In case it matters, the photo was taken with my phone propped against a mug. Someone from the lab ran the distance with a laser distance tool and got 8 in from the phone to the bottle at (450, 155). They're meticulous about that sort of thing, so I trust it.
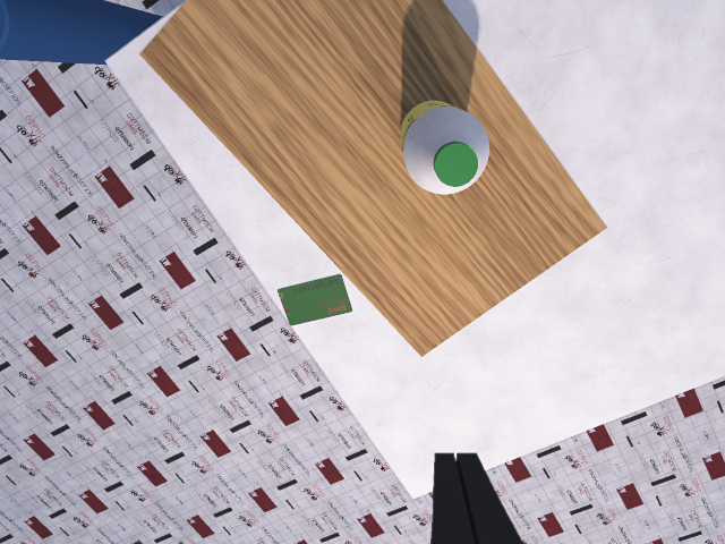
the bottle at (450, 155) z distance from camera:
8 in
